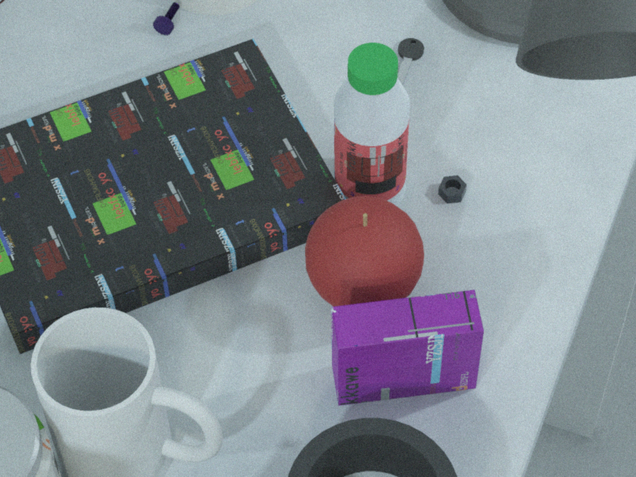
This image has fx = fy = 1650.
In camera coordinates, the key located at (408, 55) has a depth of 114 centimeters.
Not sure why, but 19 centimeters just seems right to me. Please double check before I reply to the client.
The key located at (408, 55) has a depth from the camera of 114 centimeters.
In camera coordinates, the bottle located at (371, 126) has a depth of 99 centimeters.
